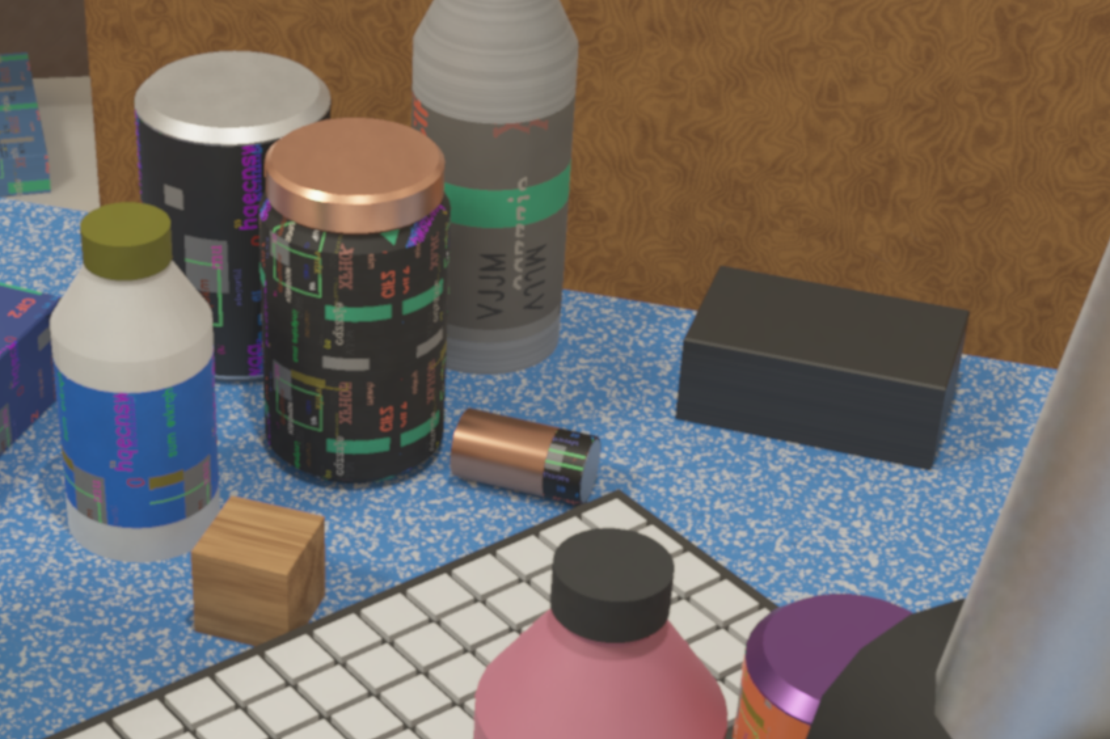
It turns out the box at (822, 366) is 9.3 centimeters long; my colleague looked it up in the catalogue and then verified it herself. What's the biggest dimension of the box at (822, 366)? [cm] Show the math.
Physical size ~ 9.3 cm (your figure)
Answer: 9.3 cm
